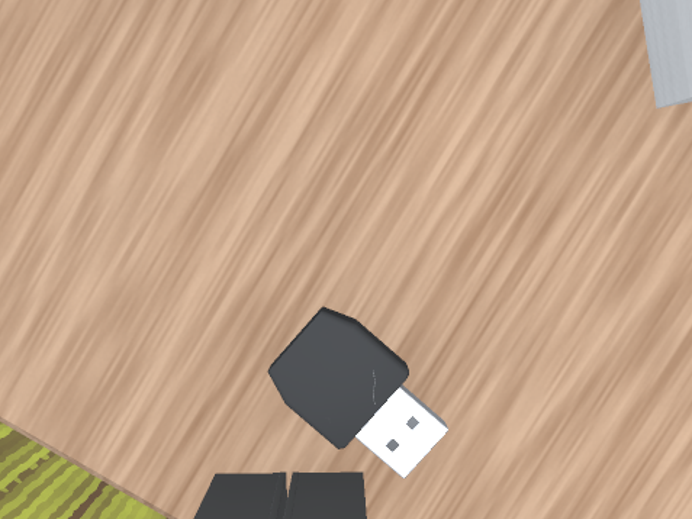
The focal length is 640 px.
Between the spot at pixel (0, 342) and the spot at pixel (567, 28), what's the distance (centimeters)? Around 11.7 cm, point to point.
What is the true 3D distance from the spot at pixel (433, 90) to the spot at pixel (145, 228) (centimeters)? I'd say 5.7 cm.
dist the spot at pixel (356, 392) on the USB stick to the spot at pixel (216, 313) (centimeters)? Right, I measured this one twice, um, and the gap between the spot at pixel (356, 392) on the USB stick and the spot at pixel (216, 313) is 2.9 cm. 2.9 cm
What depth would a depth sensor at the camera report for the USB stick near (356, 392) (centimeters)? The depth is 11 cm.
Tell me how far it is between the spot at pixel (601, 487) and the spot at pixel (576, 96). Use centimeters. 7.2 cm
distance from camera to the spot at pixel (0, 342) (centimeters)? That's 11.7 cm.
